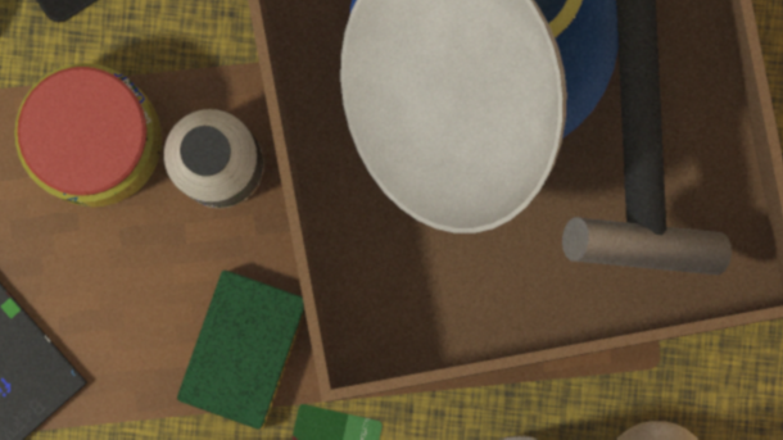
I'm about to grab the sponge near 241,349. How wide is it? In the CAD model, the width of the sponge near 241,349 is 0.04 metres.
For the sponge near 241,349, the width is 0.04 metres.
